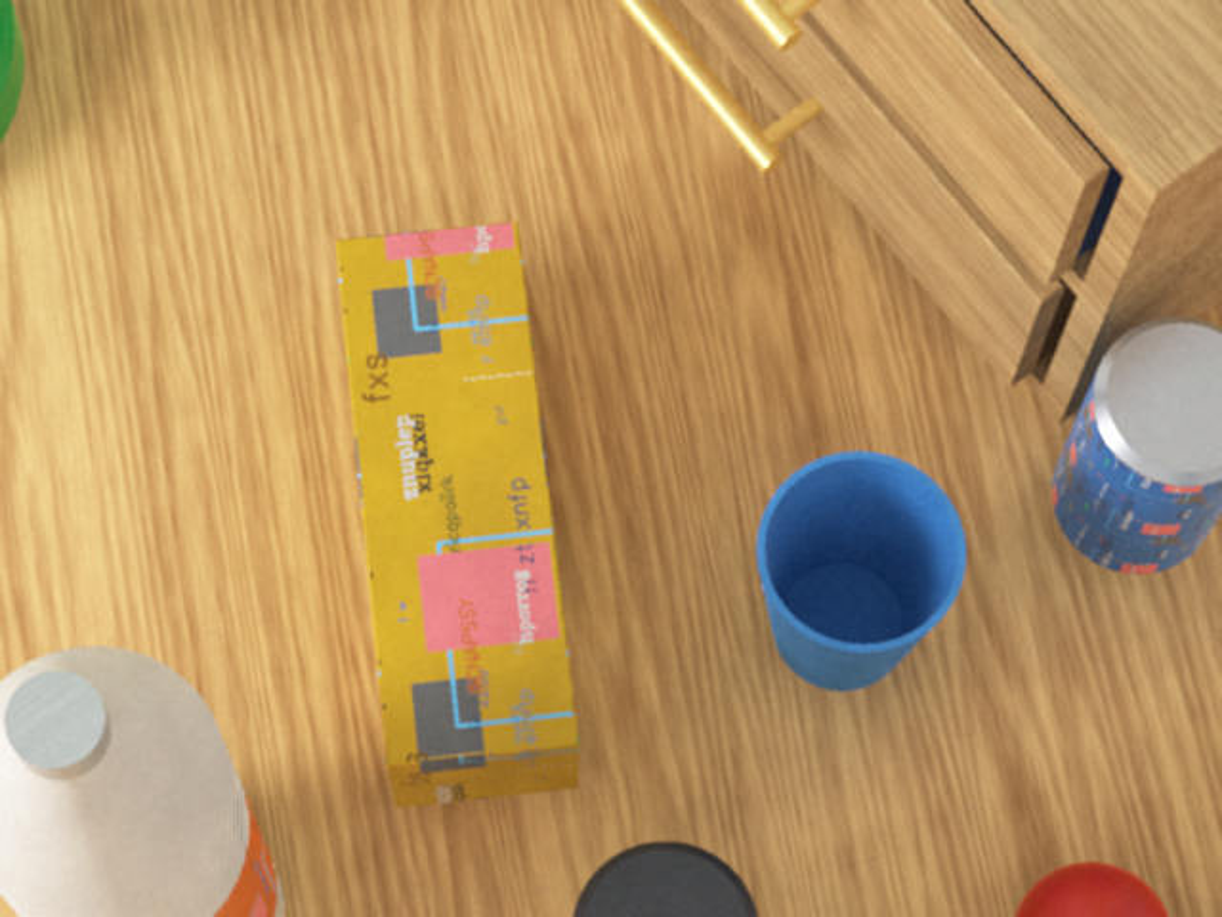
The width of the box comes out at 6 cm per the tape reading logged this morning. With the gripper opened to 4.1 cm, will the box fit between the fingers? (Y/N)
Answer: N.
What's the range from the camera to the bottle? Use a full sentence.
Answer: Relative to the camera, the bottle sits at a depth of 88.9 cm.
